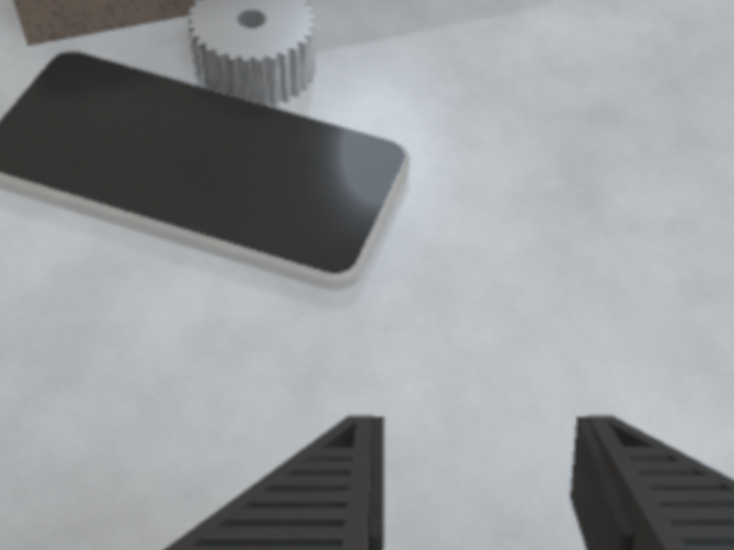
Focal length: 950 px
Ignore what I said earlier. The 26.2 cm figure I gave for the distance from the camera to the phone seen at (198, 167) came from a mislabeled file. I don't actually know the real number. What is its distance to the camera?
35.2 cm
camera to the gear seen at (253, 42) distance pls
37.2 cm
